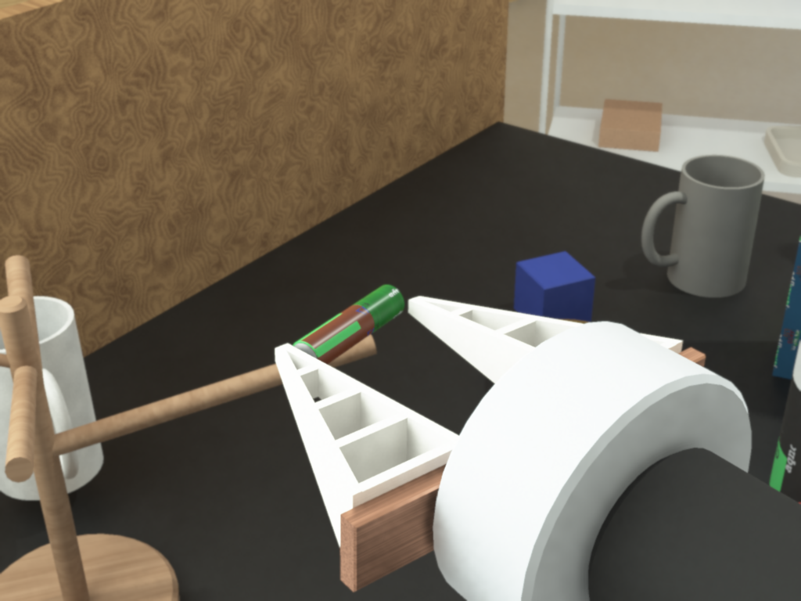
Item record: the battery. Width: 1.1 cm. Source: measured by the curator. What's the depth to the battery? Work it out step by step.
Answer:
Actual size ≈ 1.1 cm (given)
Edges: (341, 312), (360, 341)
Size in the image = √((360 − 341)² + (341 − 312)²) = 35 px
Focal length ≈ 1120 px
Depth = focal length × actual size / size in the image = 1120 × 1.1 / 35 = 35.2 cm
